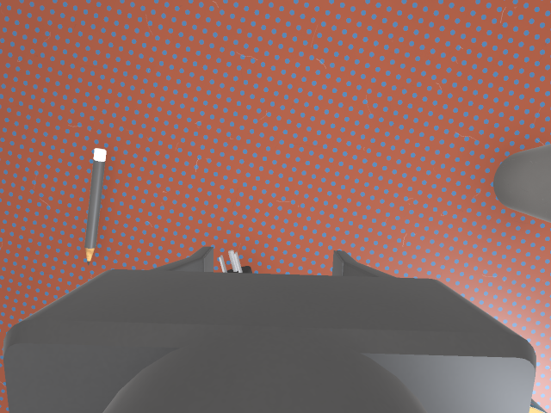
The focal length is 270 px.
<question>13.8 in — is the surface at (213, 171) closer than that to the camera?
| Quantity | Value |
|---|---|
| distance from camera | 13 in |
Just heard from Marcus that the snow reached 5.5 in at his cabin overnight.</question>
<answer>yes</answer>
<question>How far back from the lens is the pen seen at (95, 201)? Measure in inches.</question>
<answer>13 in</answer>
